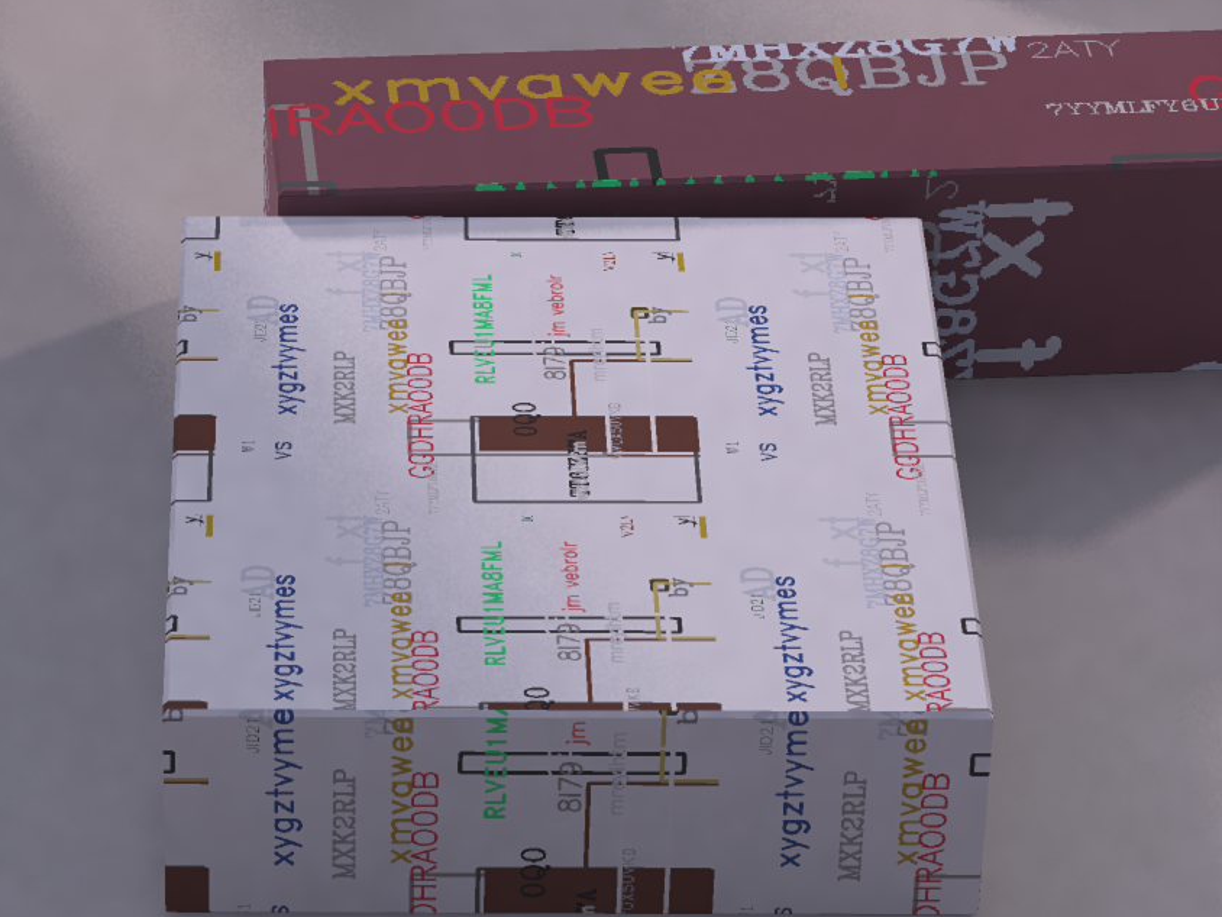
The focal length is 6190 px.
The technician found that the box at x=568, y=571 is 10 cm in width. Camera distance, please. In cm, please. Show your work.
Real size = 10.0 cm, as given
Edge pixels: (169, 564), (971, 566)
Size in the image = sqrt((971 - 169)^2 + (566 - 564)^2) = 802 px
Distance = focal length * real size / size in the image = 6190 * 10.0 / 802 = 77.2 cm
